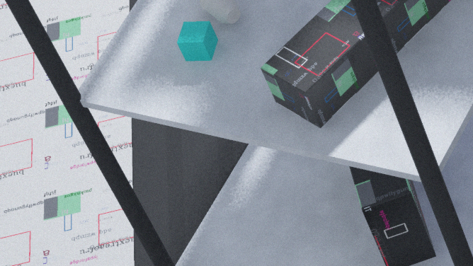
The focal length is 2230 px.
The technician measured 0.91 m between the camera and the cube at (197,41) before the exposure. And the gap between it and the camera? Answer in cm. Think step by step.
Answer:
Depth = 91.0 cm (your figure)
Answer: 91.0 cm
